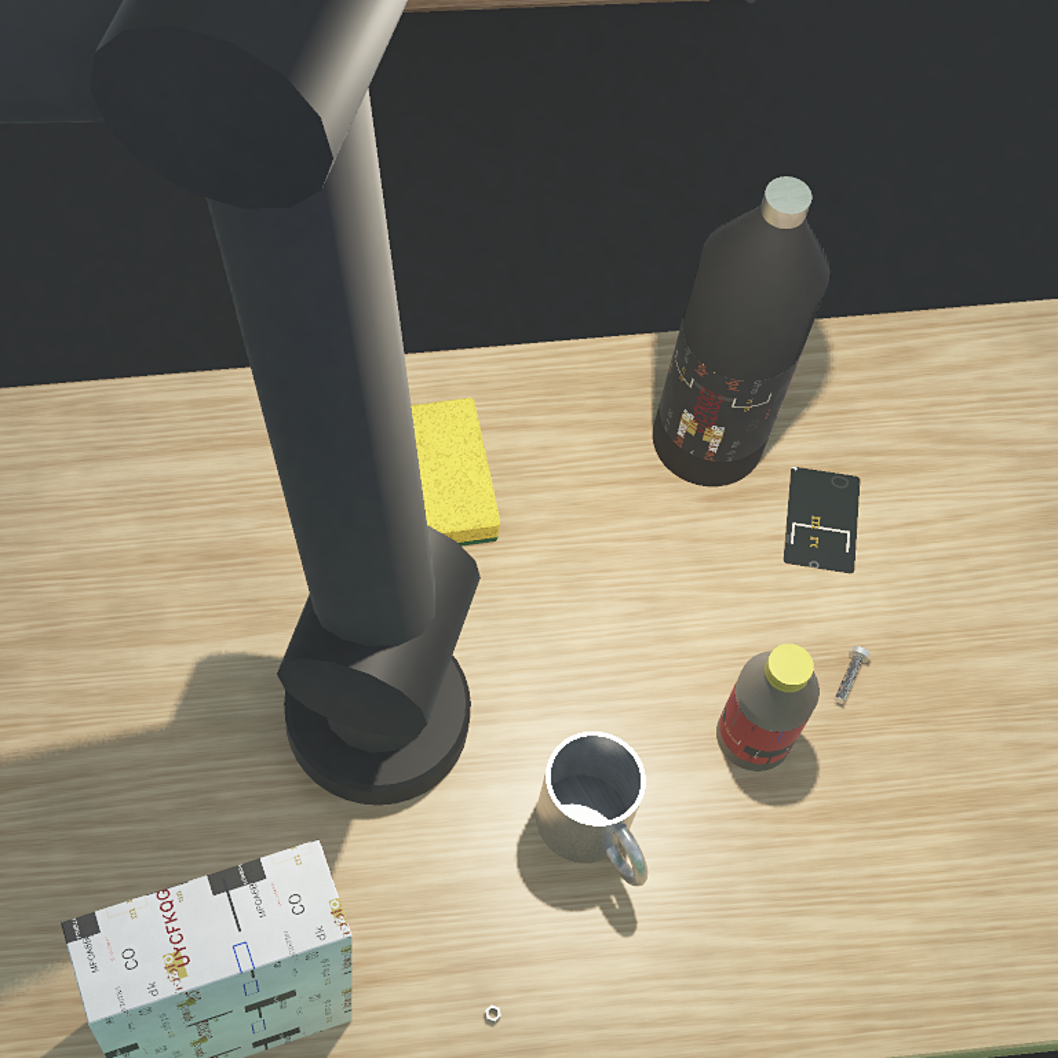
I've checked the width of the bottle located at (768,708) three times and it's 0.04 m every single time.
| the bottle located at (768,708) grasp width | 0.04 m. |
